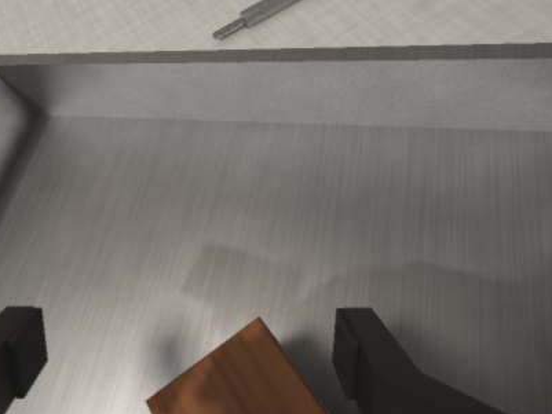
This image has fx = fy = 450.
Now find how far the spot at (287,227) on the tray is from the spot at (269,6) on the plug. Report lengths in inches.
4.9 inches.
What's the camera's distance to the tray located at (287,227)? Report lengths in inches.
7 inches.
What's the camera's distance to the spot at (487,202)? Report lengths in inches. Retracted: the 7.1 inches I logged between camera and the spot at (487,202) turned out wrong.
6.7 inches.
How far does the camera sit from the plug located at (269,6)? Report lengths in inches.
9.2 inches.
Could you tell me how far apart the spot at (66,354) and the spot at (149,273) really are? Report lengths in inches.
1.7 inches.
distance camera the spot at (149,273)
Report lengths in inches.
7 inches.
